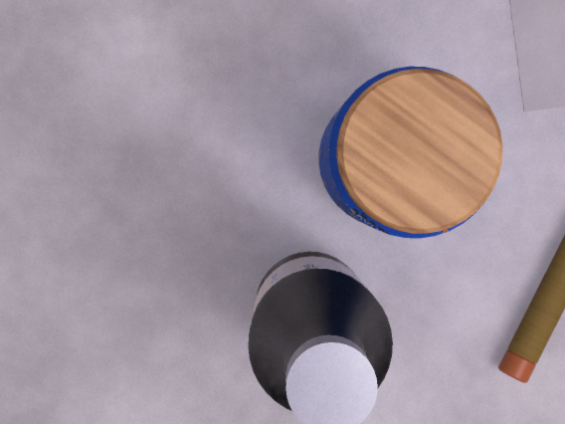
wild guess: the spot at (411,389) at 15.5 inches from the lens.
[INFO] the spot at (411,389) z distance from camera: 23 inches.
